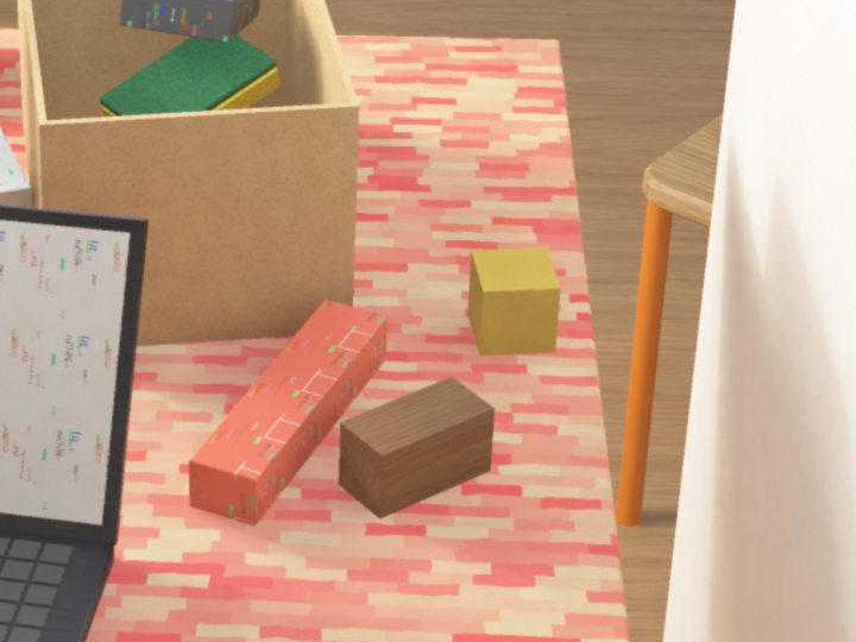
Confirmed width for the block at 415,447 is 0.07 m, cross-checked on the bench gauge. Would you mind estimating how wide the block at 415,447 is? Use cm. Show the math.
Physical size = 7.0 cm (given)
No estimate is needed, so the answer is 7.0 cm.
